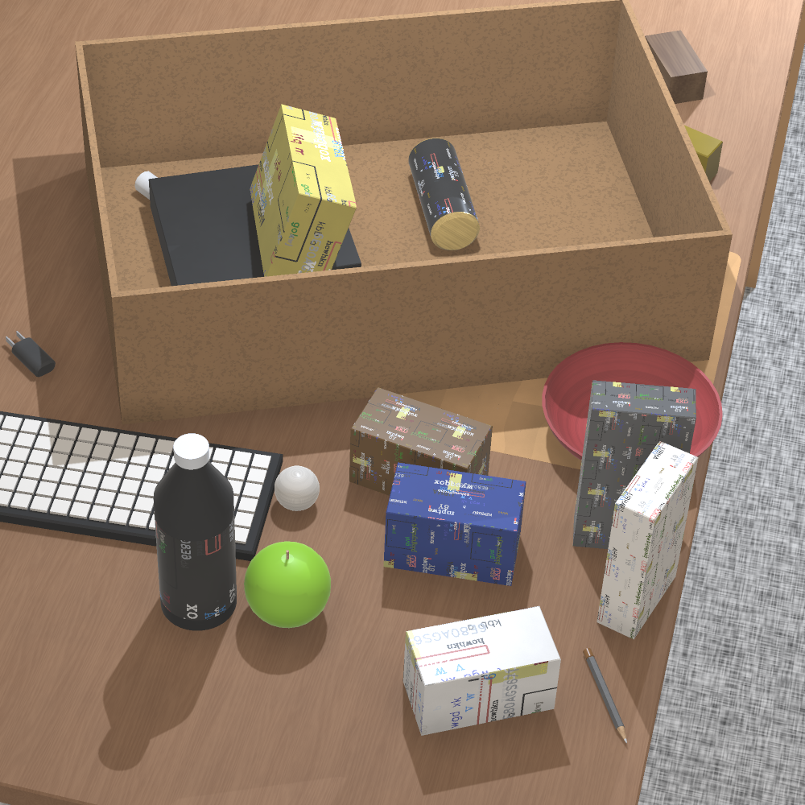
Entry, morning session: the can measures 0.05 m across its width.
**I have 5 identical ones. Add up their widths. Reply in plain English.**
Going by the figure you gave, it's 0.25 m.

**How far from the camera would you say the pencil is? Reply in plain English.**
That's 1.89 m.

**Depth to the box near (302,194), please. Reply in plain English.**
The camera is 2.07 m from the box near (302,194).

